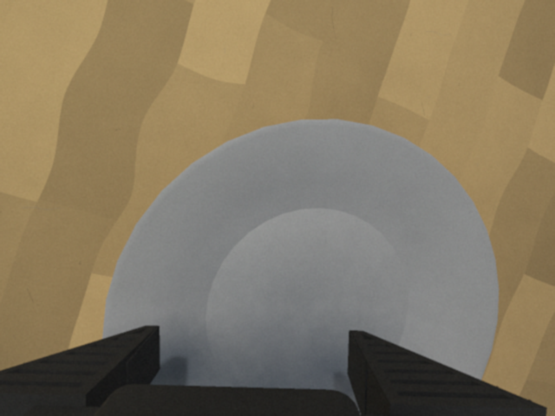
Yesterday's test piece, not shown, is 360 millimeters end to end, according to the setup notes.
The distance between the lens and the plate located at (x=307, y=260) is 179 millimeters.
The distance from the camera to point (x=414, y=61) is 184 millimeters.
